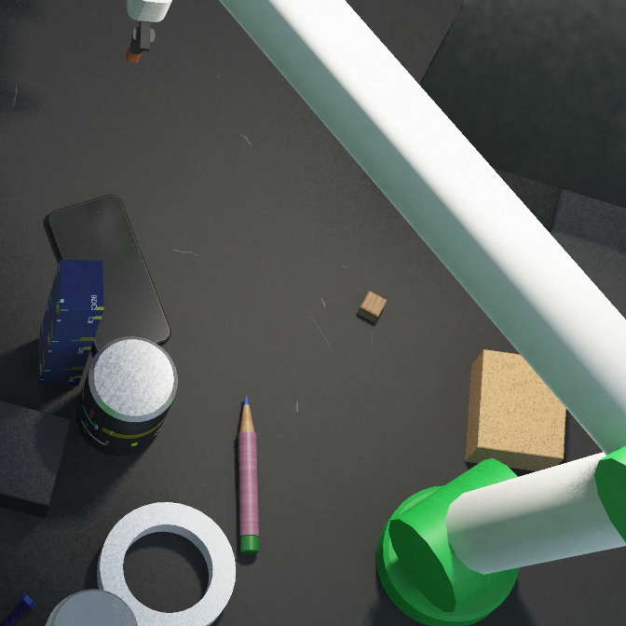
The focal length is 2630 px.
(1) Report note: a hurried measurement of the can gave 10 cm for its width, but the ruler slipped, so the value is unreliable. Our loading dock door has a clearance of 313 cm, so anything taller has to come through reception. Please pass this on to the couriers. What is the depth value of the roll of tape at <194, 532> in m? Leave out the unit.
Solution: 2.21
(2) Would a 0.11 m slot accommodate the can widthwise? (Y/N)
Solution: Y
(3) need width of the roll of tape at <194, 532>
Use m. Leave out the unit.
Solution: 0.1
